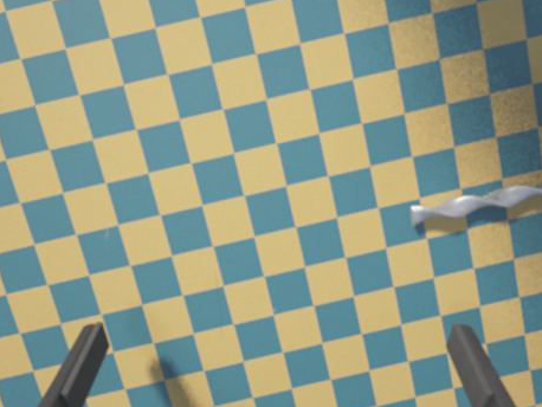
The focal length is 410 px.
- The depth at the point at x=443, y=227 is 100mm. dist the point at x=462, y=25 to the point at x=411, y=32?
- Around 12mm
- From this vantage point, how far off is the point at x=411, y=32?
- Around 94mm
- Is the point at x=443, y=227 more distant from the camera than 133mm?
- No
